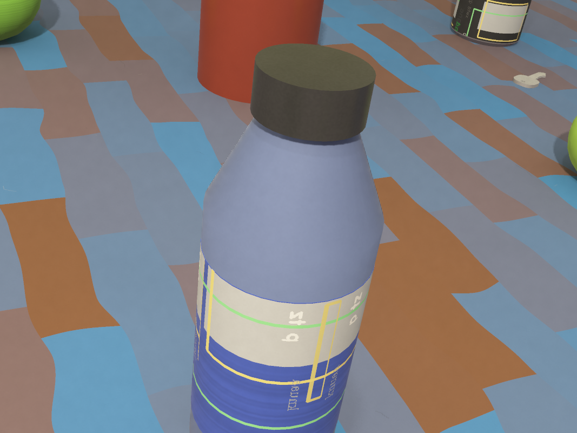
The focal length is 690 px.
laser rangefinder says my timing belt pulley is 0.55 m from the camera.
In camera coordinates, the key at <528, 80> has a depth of 0.567 m.
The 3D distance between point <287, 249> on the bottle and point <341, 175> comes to 0.023 m.
